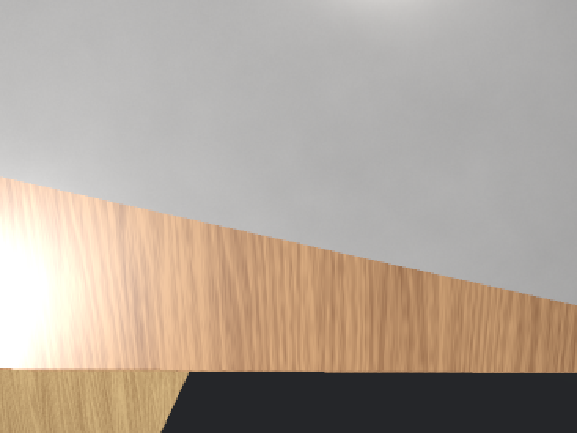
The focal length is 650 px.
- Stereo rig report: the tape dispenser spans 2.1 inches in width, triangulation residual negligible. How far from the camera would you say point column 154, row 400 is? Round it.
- 53 inches
